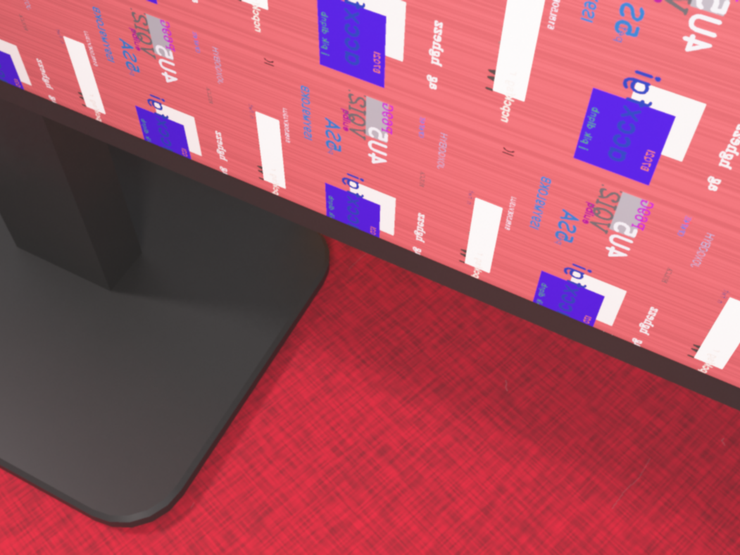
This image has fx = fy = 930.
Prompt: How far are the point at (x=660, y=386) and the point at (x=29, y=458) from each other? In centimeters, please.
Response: ~27.3 cm

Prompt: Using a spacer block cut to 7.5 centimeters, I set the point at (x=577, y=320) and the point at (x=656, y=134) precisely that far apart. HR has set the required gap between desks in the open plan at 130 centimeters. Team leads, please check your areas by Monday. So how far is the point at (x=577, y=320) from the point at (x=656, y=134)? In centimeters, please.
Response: It's 7.5 cm, as stated.

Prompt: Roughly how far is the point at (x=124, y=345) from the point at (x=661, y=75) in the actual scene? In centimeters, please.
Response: Straight line: 29.2 cm.

